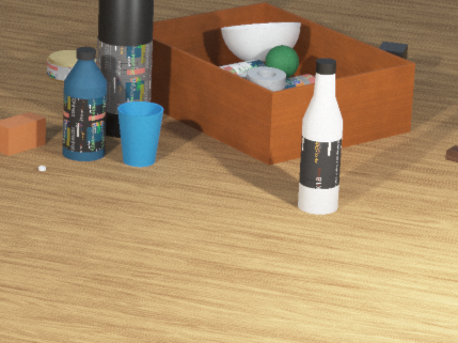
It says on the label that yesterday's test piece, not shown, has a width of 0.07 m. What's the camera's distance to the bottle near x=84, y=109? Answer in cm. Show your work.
Actual size ≈ 17.9 cm
Opposite edges: (84, 47), (84, 160)
Size in the image = 160 − 47 = 113 px
Focal length ≈ 2220 px
Depth = focal length × actual size / size in the image = 2220 × 17.9 / 113 = 351.7 cm
